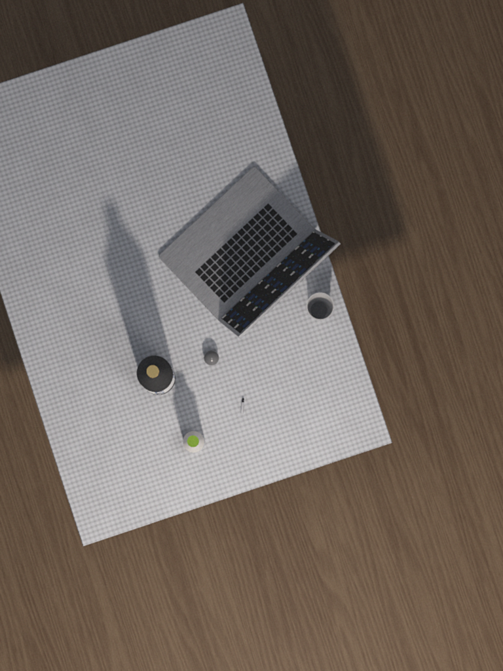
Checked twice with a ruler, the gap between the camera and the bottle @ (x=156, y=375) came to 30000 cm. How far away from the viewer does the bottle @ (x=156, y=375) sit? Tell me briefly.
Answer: I think there's been a mix-up: it looks like 495 cm, not 30000 cm.
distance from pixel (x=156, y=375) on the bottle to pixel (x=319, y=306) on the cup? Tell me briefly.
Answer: About 55 cm apart.
